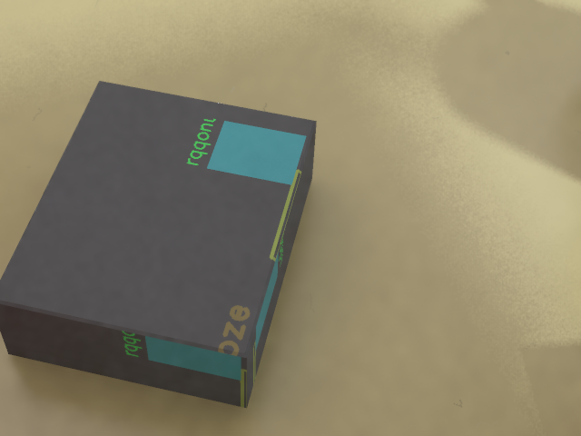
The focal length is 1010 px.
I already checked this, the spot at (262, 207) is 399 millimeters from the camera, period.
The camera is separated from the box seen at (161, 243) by 386 millimeters.
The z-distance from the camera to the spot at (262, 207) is 399 millimeters.
